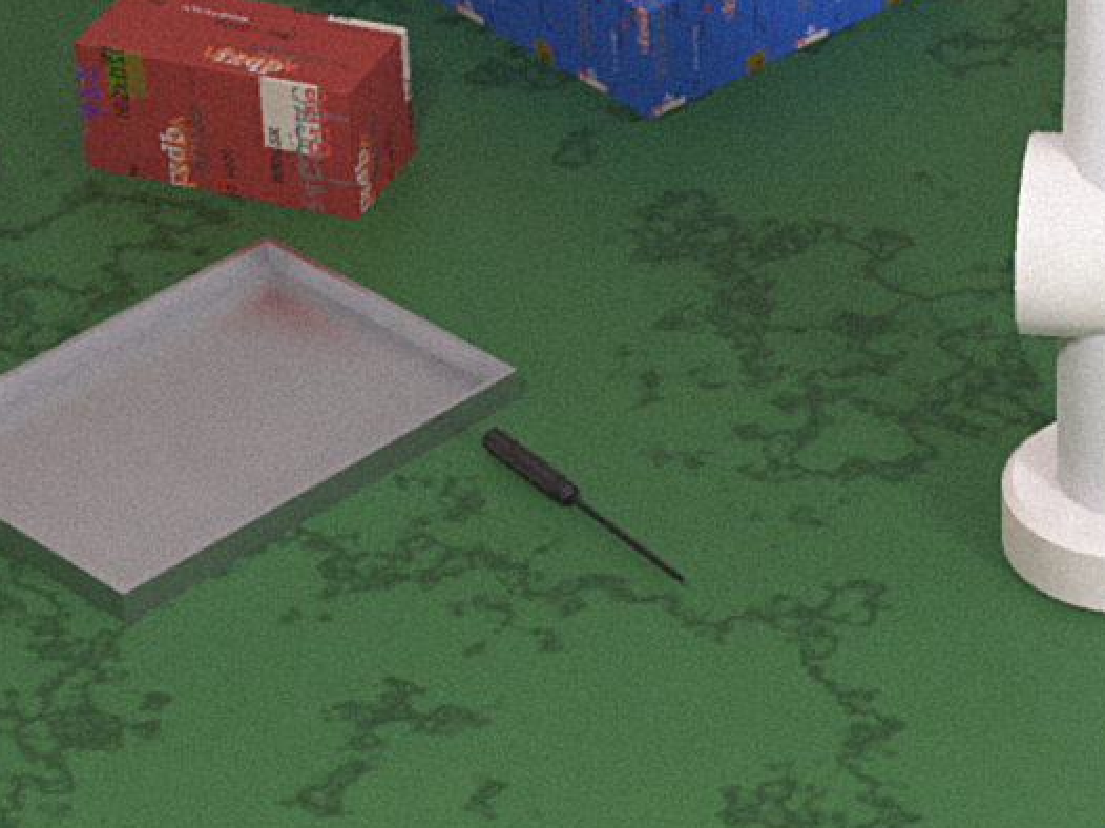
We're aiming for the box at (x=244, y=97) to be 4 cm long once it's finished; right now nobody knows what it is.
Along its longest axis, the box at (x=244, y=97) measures 16 cm.
